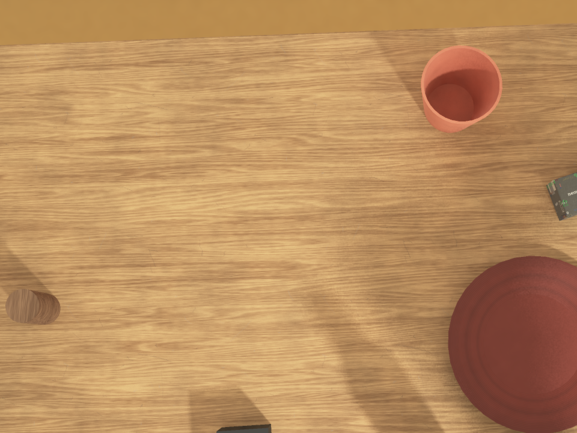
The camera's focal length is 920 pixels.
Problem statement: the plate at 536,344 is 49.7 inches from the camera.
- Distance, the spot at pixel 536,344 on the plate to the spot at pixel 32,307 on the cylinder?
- 26.8 inches
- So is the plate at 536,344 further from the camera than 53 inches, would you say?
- No
